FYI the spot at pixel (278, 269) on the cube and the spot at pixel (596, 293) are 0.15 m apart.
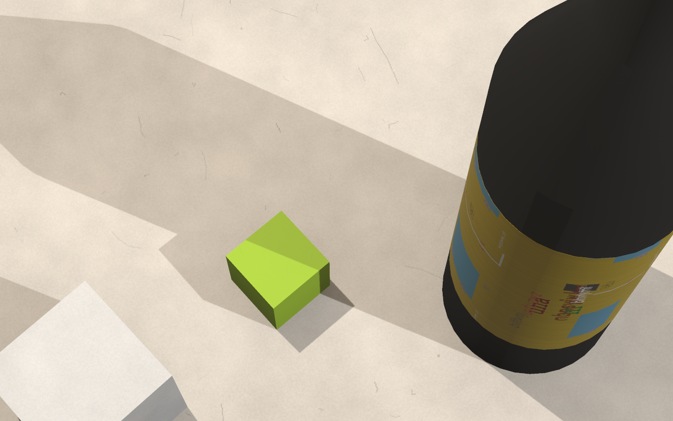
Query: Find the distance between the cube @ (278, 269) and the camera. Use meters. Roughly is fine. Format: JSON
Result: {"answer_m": 0.54}
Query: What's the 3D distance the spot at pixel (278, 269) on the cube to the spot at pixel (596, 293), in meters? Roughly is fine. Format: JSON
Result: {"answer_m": 0.15}
